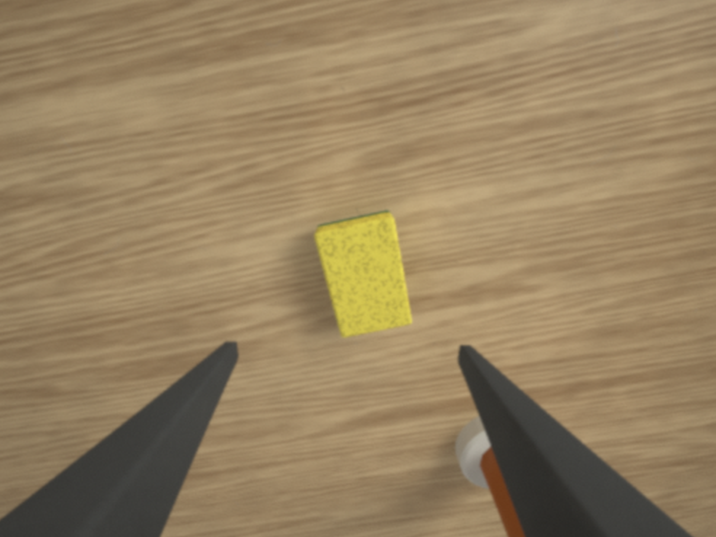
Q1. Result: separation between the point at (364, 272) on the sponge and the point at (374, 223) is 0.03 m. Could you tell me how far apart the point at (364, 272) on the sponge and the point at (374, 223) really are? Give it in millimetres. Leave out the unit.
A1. 30

